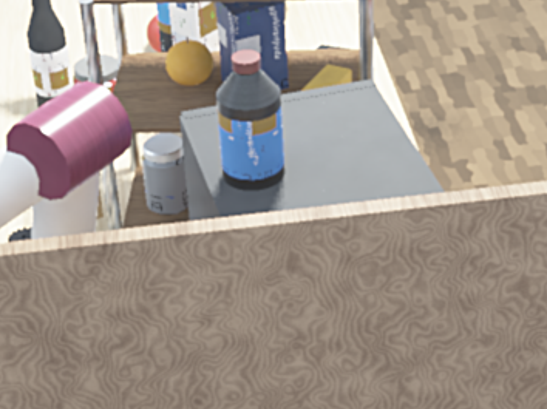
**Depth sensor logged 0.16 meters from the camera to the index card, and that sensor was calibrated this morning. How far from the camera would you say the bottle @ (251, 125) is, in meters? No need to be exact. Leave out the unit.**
1.7

